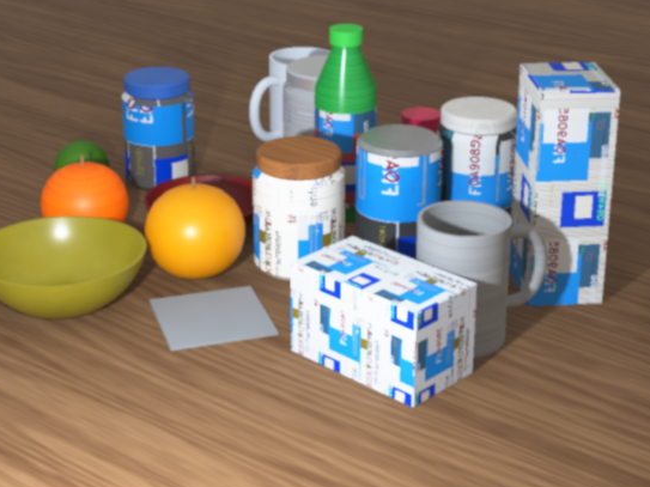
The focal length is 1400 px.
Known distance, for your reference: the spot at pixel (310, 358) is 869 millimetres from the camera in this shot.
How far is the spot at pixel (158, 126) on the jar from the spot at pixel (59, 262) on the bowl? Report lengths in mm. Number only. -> 168
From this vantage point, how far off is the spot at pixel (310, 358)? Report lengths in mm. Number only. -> 869
